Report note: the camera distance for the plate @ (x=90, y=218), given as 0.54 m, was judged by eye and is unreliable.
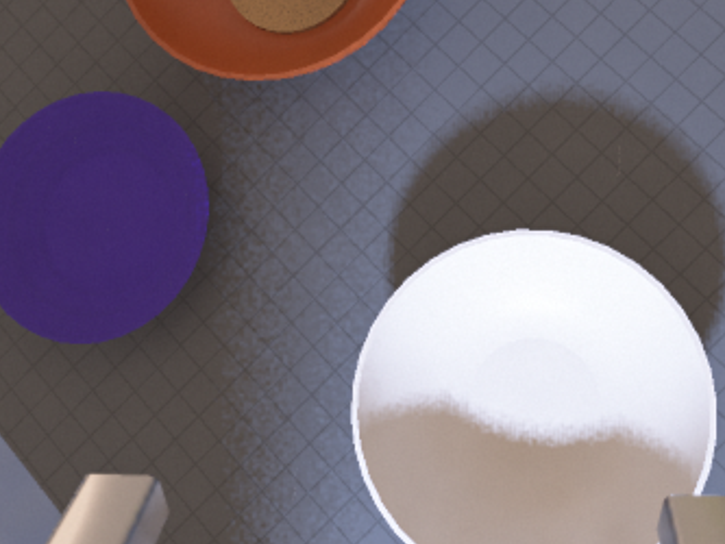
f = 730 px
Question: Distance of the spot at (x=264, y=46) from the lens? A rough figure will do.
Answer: Around 0.45 m.

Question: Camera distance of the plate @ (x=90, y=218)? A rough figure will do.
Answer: Around 0.48 m.

